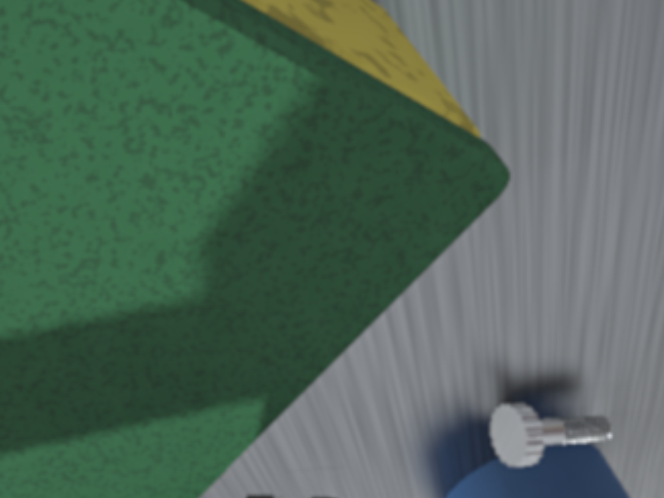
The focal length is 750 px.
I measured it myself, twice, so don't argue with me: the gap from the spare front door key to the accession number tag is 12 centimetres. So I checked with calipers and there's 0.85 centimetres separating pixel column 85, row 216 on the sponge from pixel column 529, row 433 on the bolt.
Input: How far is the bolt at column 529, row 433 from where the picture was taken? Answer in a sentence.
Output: The bolt at column 529, row 433 sits about 17.5 centimetres away.
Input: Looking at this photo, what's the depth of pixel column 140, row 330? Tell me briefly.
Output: Estimated at 7.7 centimetres.
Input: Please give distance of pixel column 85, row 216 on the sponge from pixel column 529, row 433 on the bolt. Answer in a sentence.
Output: Roughly 13.5 centimetres. The 0.85 centimetres figure must have the wrong number or unit.
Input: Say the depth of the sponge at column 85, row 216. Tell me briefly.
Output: 6.5 centimetres from the camera.
